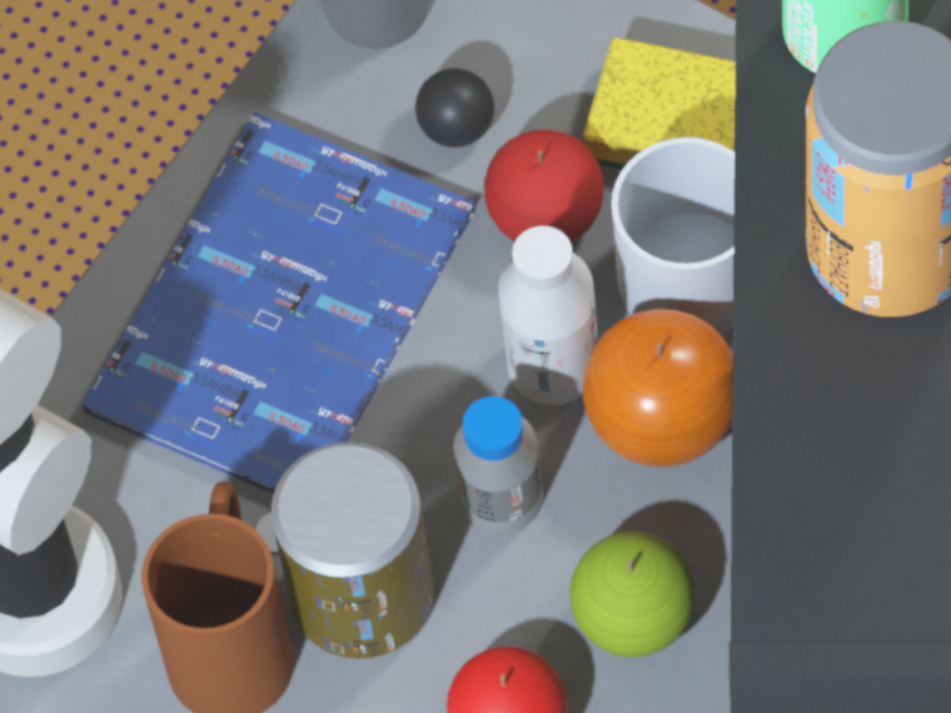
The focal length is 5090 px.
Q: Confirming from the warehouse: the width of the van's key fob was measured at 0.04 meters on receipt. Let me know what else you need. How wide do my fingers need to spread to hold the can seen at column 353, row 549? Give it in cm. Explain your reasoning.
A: Depth ≈ 252.5 cm
Edges: (281, 566), (424, 535)
Span in the image = sqrt((424 - 281)^2 + (566 - 535)^2) = 146 px
Real span = depth * span in the image / focal length = 252.5 * 146 / 5090 = 7.2 cm
